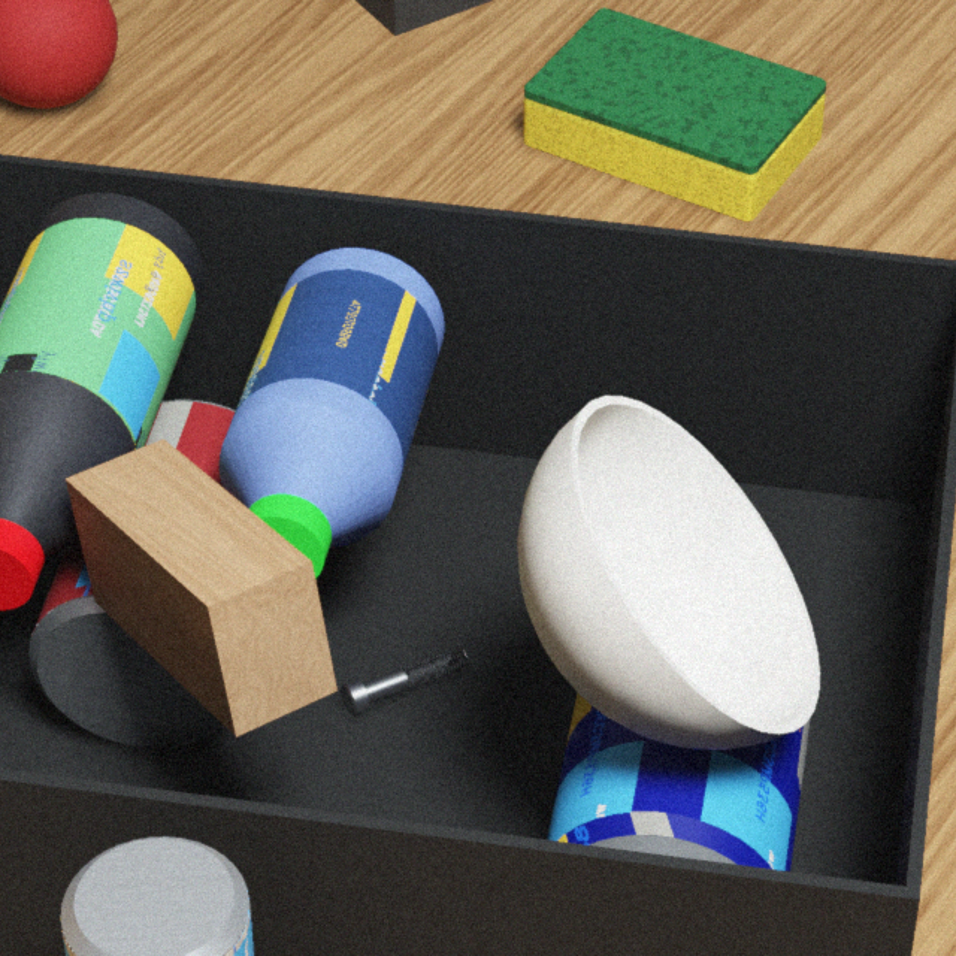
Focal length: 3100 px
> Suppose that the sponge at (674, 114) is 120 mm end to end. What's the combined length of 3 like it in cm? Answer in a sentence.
That comes to 36 cm.
